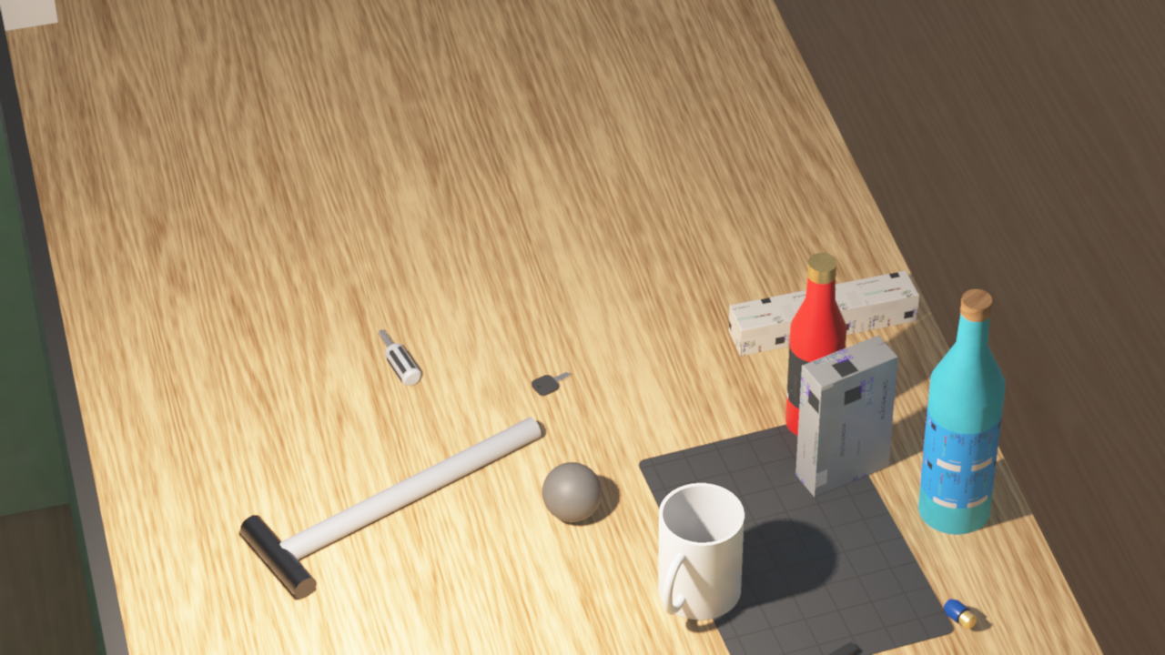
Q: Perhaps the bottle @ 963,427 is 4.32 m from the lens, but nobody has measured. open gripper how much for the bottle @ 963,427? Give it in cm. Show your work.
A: Distance ≈ 310.5 cm
Edges: (927, 408), (1001, 415)
Size in pixels = √((1001 - 927)² + (415 - 408)²) = 74 px
Focal length ≈ 3060 px
Real size = distance · size in pixels / focal length = 310.5 · 74 / 3060 = 7.5 cm
